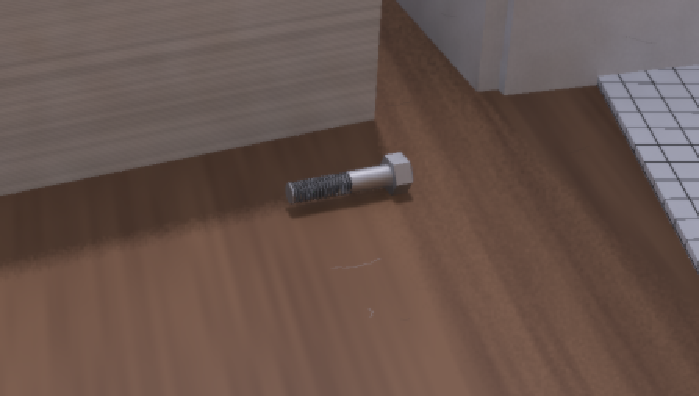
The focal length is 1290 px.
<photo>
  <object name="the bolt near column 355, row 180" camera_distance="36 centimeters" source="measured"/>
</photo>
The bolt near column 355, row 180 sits 36 centimeters from the camera.
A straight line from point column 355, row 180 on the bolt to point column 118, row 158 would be 7 centimeters long.
